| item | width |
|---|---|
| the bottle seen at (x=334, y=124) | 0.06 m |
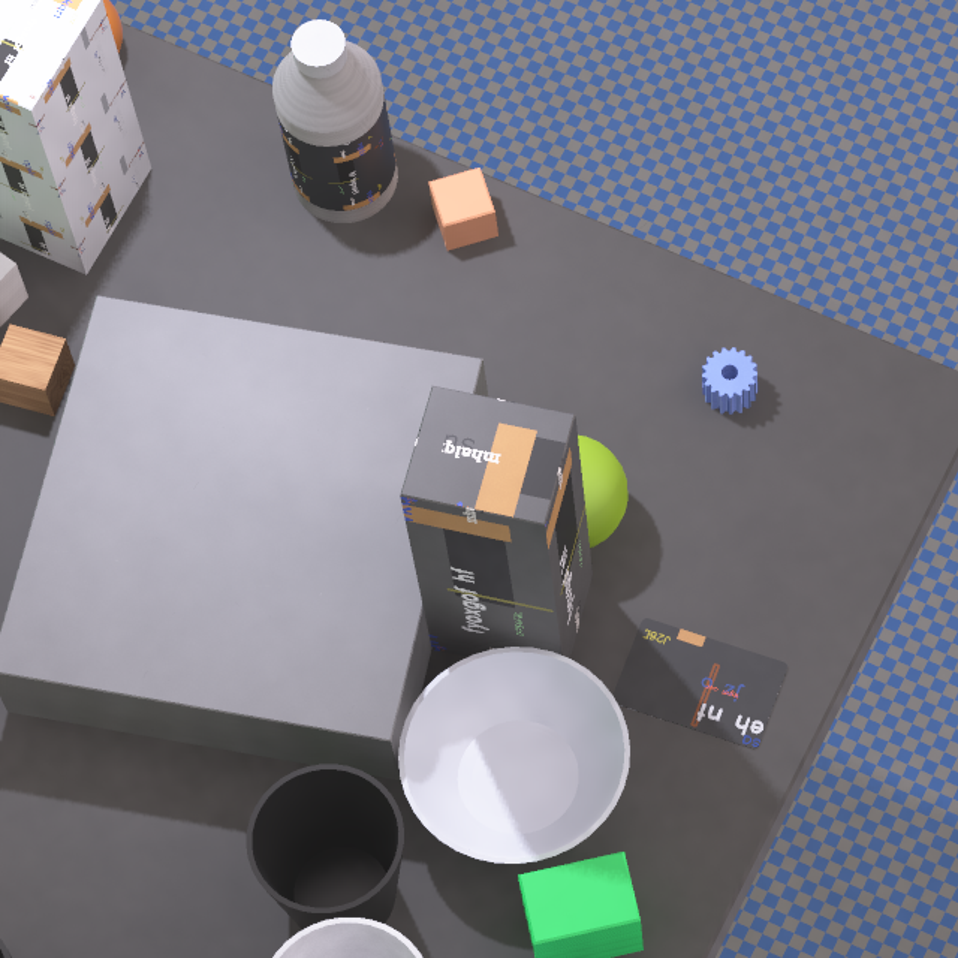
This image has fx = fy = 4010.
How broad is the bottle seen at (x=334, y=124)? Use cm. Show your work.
Actual span = 6.0 cm (as stated)
There's nothing to calculate: the width is 6.0 cm.
